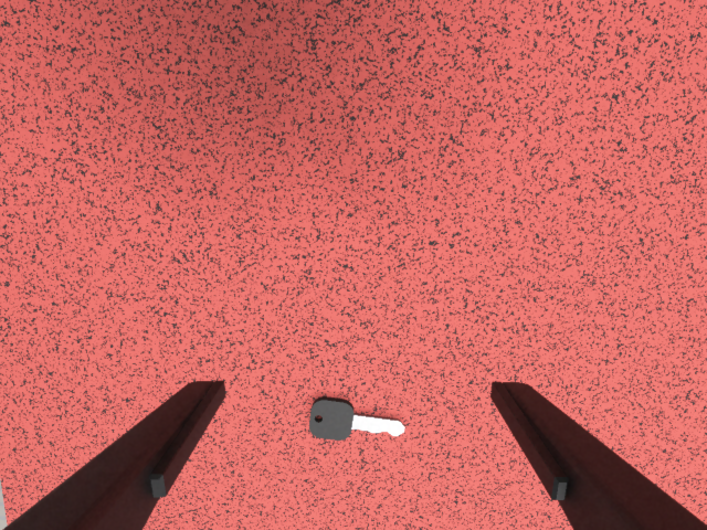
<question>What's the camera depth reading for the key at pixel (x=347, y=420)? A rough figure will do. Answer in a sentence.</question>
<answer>Seen from the camera, the key at pixel (x=347, y=420) lies at a depth of 0.18 m.</answer>
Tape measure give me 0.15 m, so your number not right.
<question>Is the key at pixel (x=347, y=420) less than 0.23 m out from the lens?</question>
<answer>Yes</answer>
